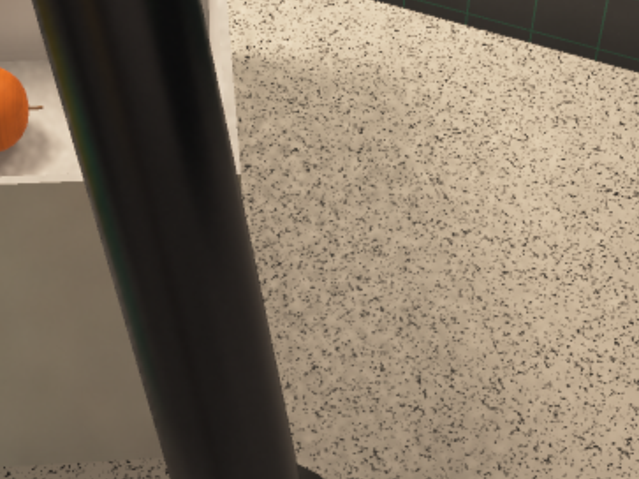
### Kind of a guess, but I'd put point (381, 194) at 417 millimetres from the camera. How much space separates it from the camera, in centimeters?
101.1 centimetres

